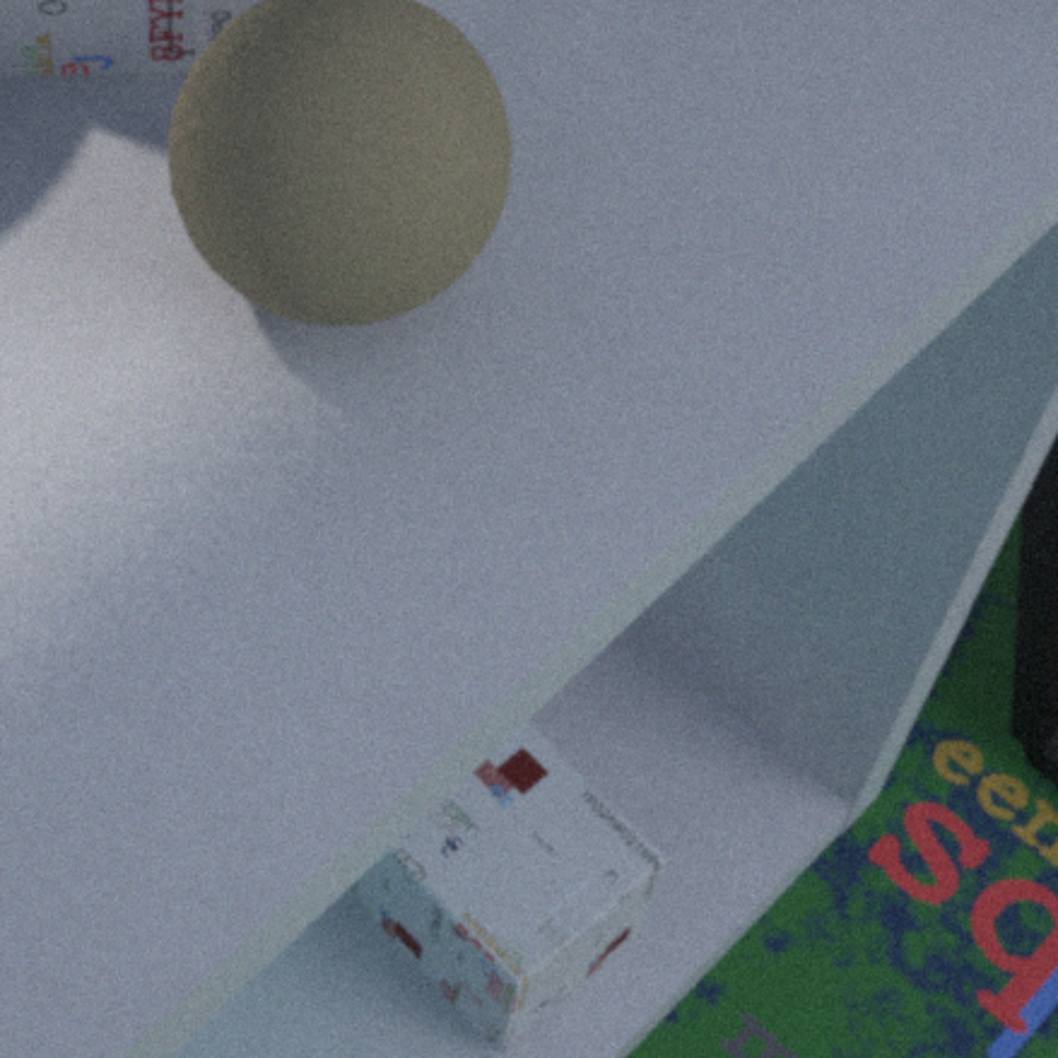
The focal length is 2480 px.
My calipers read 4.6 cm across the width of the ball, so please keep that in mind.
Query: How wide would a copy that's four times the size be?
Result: Going by the figure you gave, it's 18.4 cm.
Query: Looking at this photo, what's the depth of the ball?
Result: It's 32.1 cm away.
